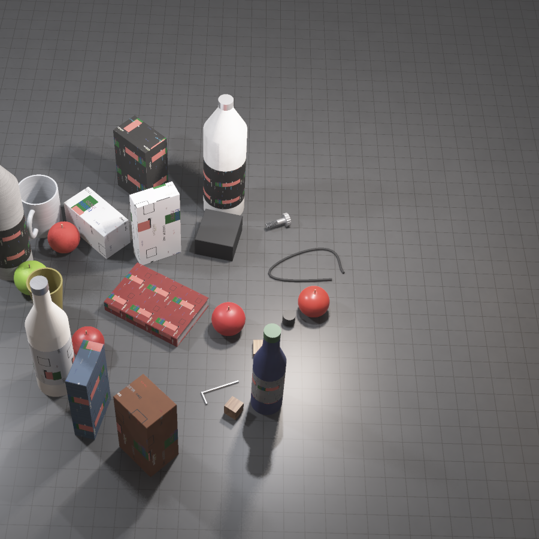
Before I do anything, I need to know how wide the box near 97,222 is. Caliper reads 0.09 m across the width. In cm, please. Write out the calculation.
Real size = 9.0 cm (given)
So the width is 9.0 cm.
